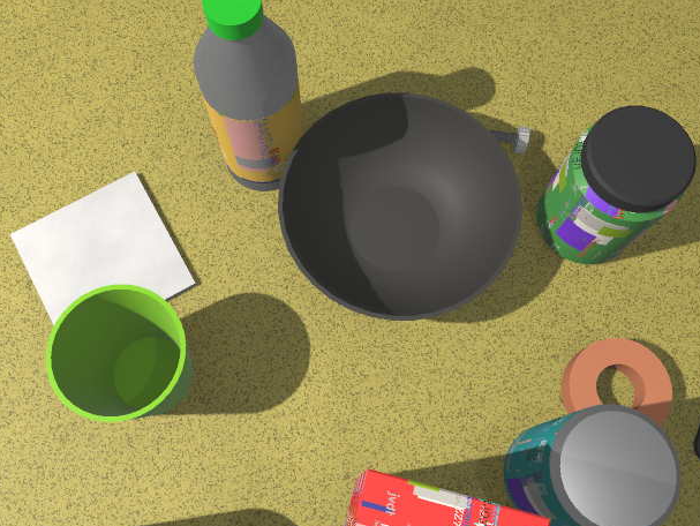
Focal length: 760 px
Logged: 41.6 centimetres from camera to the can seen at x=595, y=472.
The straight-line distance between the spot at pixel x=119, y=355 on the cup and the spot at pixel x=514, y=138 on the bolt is 34.9 centimetres.
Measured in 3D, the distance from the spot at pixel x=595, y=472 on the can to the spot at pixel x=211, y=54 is 32.5 centimetres.
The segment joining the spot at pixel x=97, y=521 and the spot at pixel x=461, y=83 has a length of 44.2 centimetres.
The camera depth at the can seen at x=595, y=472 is 41.6 centimetres.
